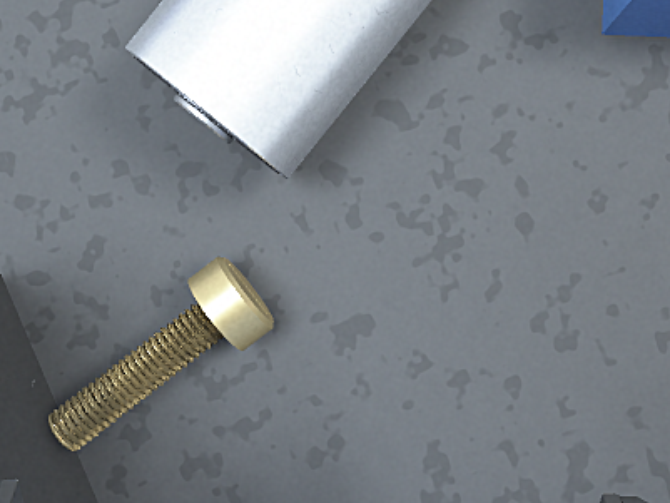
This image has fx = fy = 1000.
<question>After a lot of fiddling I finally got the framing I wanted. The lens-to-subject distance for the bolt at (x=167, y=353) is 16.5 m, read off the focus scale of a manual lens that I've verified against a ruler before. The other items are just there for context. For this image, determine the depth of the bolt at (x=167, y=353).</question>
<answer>That 16.5 m doesn't fit this picture. I'd estimate 16.5 centimetres.</answer>
